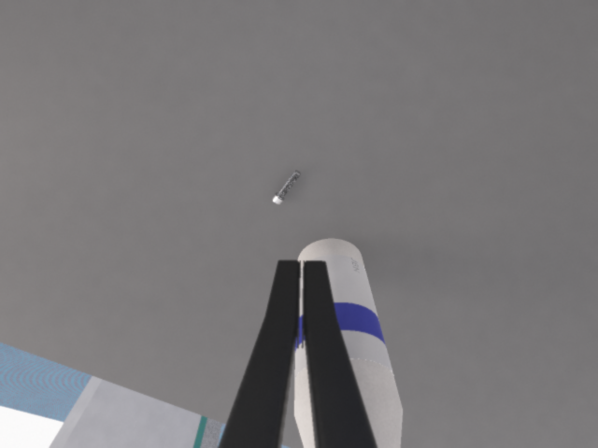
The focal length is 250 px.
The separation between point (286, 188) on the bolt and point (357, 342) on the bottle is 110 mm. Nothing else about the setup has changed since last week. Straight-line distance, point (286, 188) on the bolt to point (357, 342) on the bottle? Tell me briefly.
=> Based on your figure, 110 mm.
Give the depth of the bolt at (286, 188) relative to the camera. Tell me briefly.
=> 182 mm.
